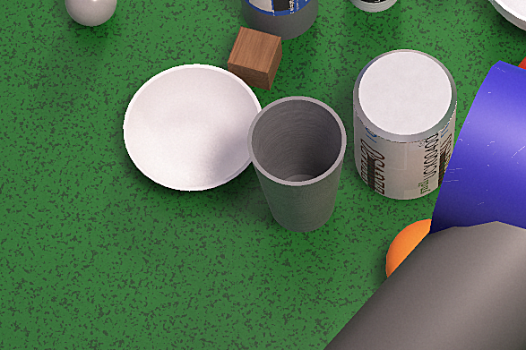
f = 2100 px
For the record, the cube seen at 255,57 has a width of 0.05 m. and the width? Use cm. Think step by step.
True size = 5.0 cm (given)
So the width is 5.0 cm.
